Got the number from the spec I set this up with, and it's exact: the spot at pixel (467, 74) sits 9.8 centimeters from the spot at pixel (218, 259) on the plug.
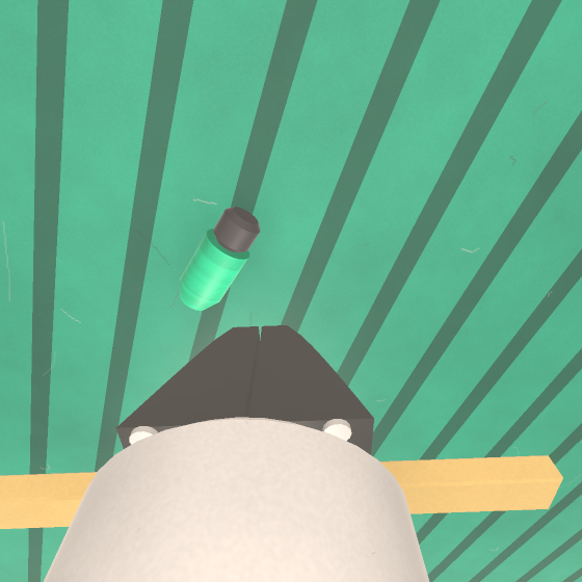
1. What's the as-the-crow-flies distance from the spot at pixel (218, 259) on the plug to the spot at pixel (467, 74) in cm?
9.8 centimeters
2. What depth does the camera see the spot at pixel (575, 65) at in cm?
Approx. 12.1 centimeters
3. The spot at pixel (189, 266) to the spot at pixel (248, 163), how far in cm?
Approx. 4.2 centimeters
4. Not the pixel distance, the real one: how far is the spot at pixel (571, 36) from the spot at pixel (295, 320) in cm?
Approx. 13 centimeters
